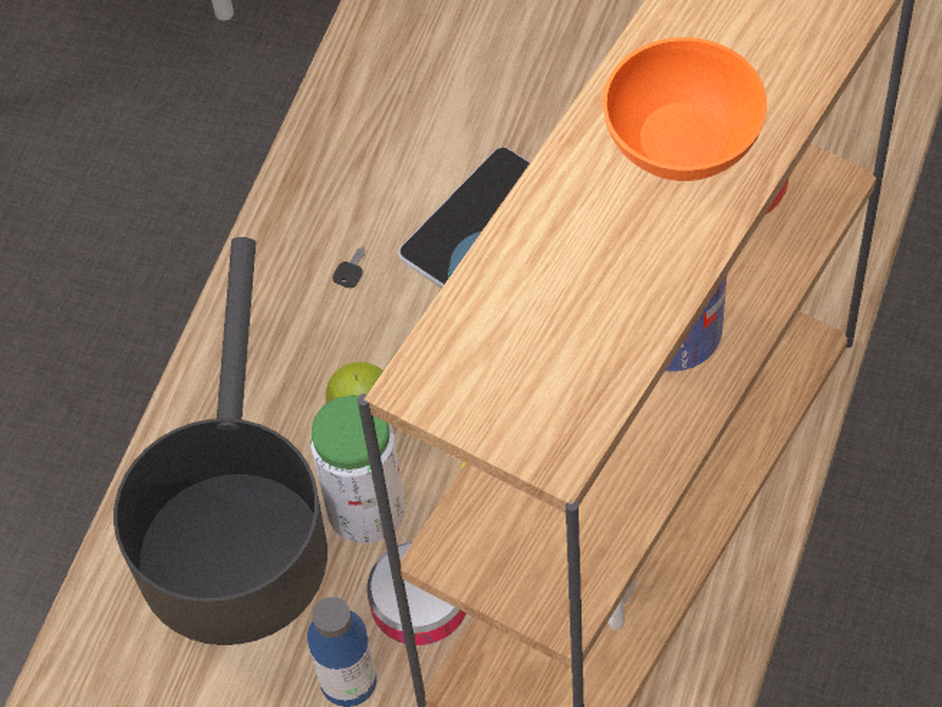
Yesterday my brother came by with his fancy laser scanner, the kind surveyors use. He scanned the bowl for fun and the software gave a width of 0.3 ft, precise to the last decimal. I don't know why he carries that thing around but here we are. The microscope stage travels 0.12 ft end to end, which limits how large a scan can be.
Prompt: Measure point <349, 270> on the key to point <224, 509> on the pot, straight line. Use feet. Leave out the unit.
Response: 0.7

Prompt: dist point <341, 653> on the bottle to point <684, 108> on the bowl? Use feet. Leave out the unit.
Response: 1.5

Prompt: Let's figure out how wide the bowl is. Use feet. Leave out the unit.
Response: 0.3

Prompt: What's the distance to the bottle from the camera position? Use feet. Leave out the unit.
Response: 5

